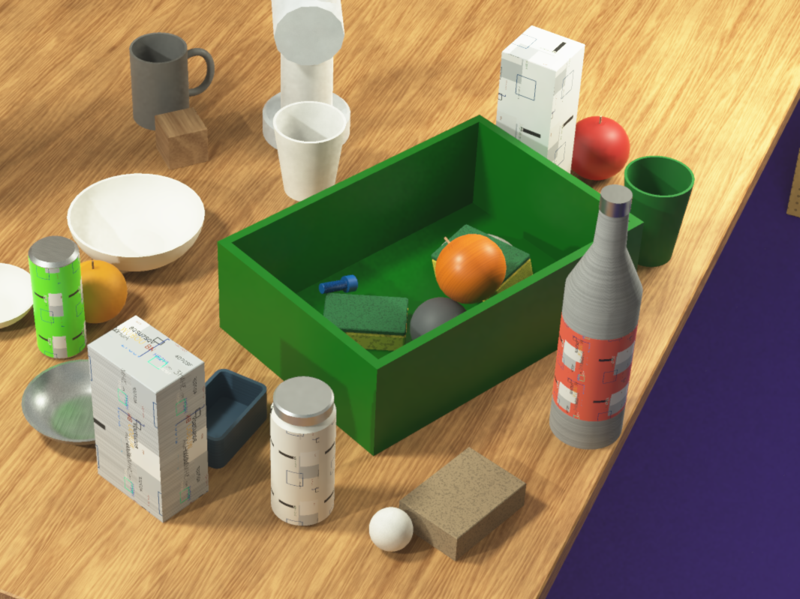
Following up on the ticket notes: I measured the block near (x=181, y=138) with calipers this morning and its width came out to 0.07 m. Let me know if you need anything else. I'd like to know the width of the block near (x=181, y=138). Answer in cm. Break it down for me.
Physical size ≈ 7.0 cm (your figure)
There's nothing to calculate: the width is 7.0 cm.
